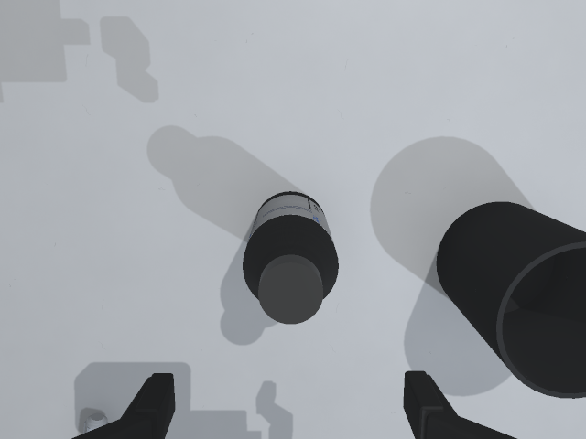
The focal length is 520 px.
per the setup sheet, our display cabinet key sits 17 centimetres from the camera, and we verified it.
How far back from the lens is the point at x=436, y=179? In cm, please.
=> about 36.3 centimetres
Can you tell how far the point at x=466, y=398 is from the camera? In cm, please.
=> about 40 centimetres
